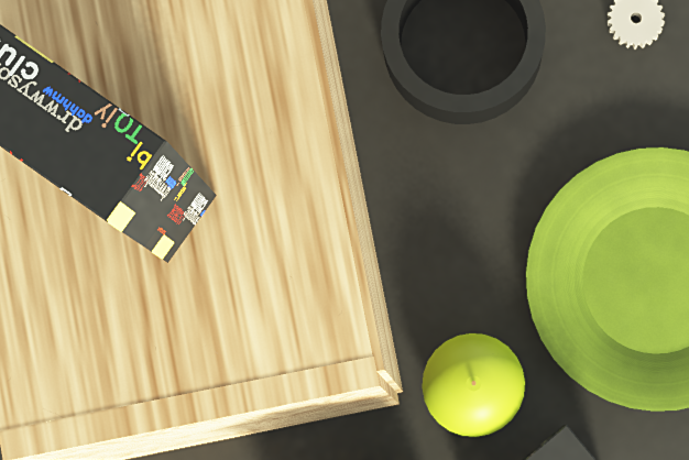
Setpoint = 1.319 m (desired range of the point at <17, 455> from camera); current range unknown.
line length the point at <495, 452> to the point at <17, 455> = 0.402 m.
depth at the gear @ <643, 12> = 1.359 m.
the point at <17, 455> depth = 1.022 m.
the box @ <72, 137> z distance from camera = 0.856 m.
